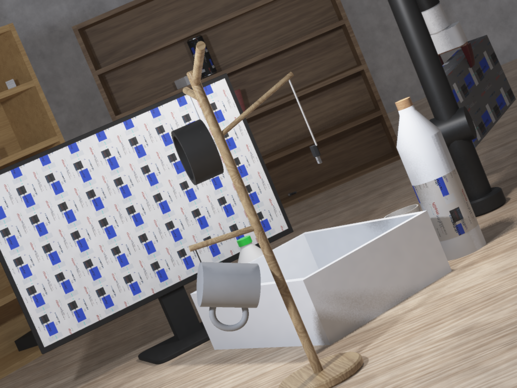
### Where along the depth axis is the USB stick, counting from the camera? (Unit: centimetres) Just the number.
195

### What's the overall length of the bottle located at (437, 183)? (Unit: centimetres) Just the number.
31

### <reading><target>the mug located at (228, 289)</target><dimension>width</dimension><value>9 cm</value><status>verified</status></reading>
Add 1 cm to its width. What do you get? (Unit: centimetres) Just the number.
10

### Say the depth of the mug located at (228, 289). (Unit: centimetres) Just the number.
181

